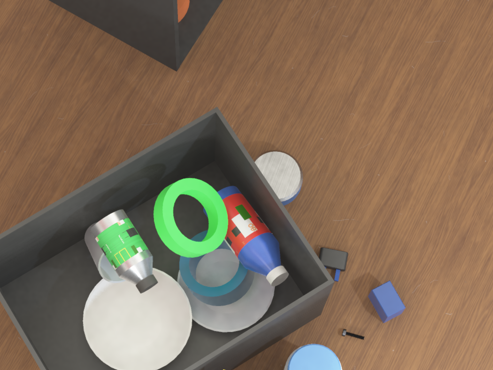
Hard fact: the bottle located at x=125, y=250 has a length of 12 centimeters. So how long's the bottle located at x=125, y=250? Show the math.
Actual span ≈ 12.0 cm (from the question)
No estimate is needed, so the answer is 12.0 cm.
